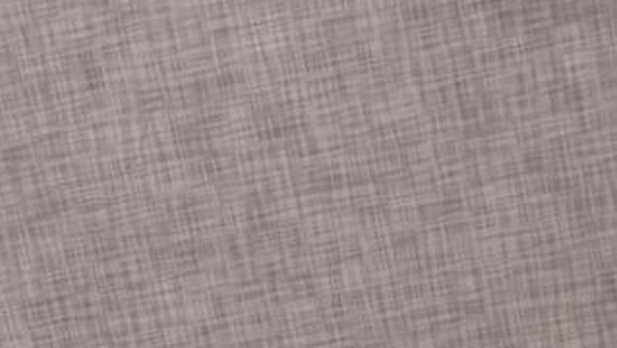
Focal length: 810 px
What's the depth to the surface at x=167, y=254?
30 centimeters
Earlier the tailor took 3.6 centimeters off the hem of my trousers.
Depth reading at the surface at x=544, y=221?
30.9 centimeters
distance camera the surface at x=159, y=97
29 centimeters
